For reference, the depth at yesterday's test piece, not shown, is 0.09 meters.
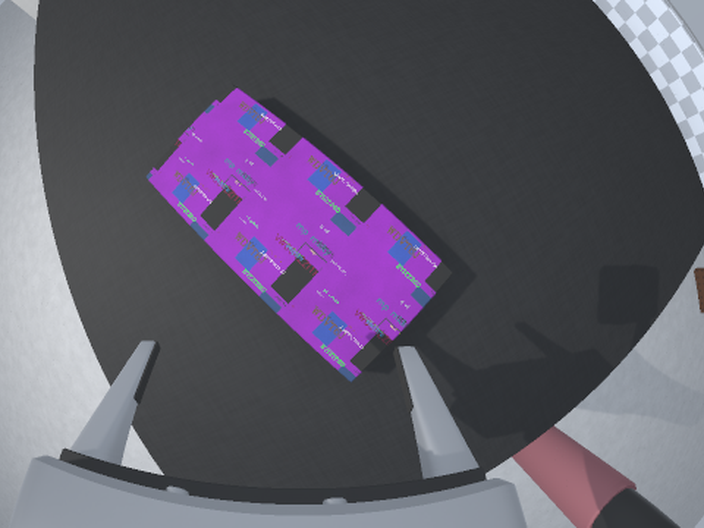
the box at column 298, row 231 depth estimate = 0.2 meters
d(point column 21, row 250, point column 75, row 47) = 1.45 meters
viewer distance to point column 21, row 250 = 0.93 meters
